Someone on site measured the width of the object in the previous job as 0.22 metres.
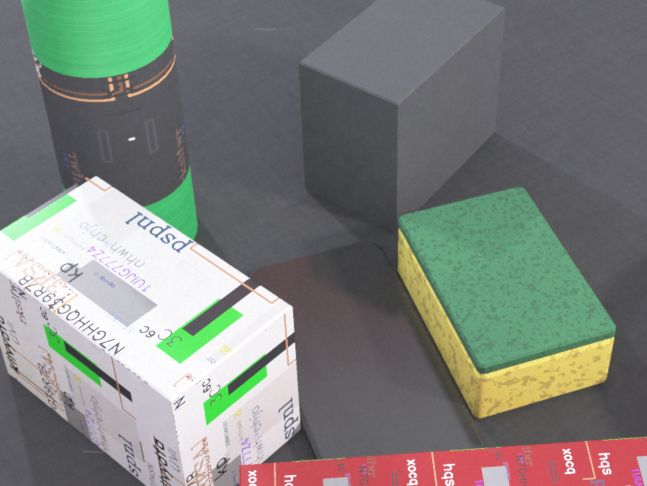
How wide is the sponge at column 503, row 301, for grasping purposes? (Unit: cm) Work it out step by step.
Depth ≈ 57.5 cm
Opposite edges: (431, 335), (573, 261)
Apparent size = sqrt((573 - 431)^2 + (335 - 261)^2) = 160 px
Focal length ≈ 1280 px
Real size = depth * apparent size / focal length = 57.5 * 160 / 1280 = 7.2 cm
